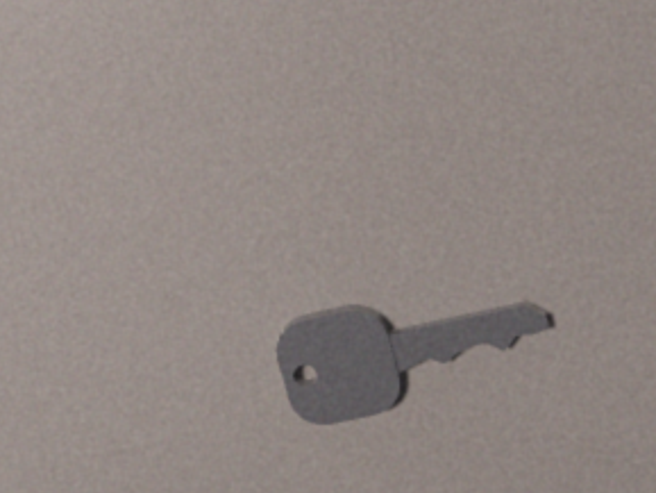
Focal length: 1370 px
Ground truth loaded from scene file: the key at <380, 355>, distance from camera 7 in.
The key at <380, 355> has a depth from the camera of 7 in.
